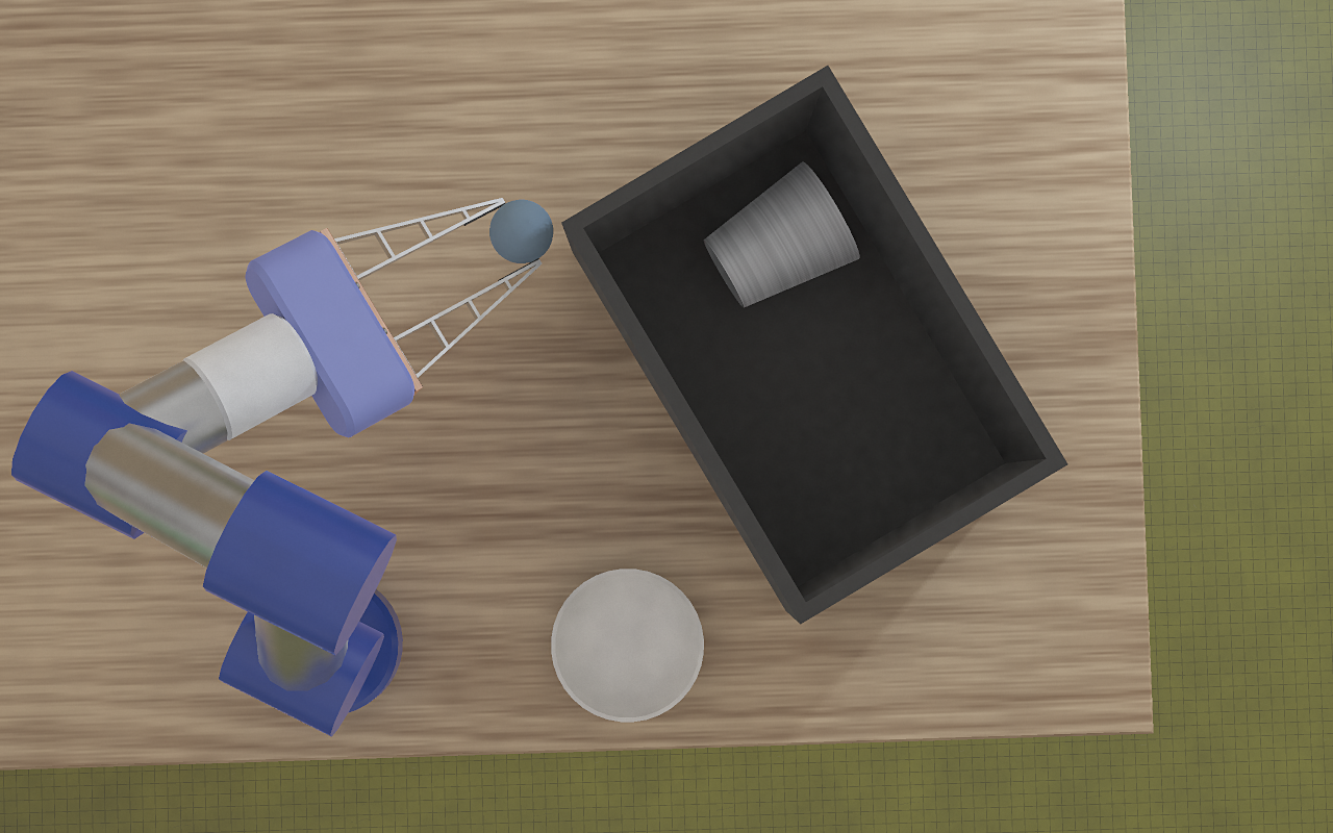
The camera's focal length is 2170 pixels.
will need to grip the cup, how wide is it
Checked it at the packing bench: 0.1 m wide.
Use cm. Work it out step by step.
Real size ≈ 10.0 cm (given)
So the width is 10.0 cm.
